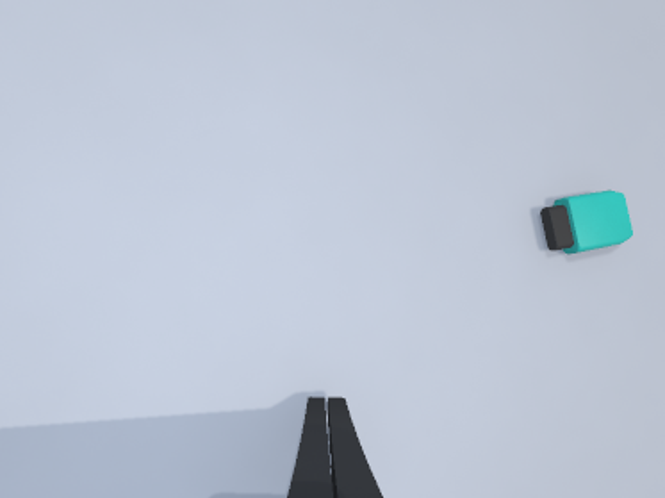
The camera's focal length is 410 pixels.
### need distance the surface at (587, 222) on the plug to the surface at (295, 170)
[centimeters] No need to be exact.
12cm

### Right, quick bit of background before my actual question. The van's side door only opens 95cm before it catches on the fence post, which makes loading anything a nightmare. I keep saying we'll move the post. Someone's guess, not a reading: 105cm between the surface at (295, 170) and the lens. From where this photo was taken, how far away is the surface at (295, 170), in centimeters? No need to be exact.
15cm

